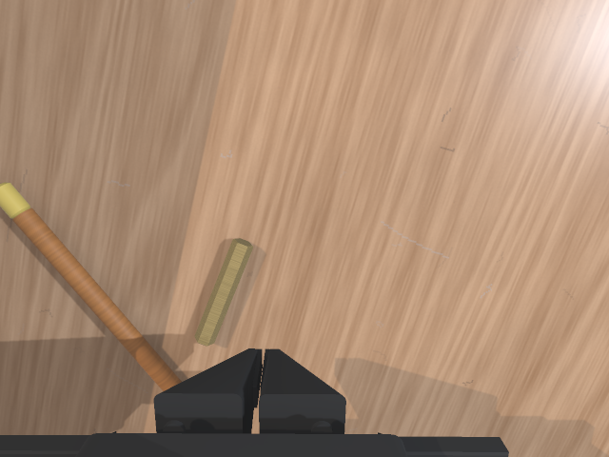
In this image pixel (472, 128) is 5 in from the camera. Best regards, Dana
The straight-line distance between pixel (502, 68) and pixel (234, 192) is 3 in.
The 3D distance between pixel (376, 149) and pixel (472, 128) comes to 1 in.
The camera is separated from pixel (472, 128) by 5 in.
